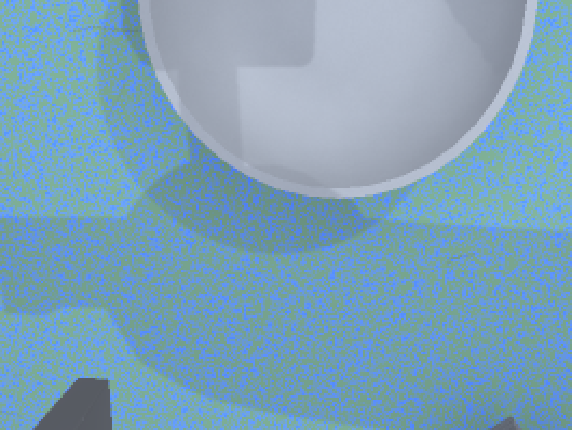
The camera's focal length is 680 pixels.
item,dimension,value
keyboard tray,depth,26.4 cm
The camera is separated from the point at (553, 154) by 21.4 cm.
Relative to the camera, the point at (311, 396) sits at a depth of 24.7 cm.
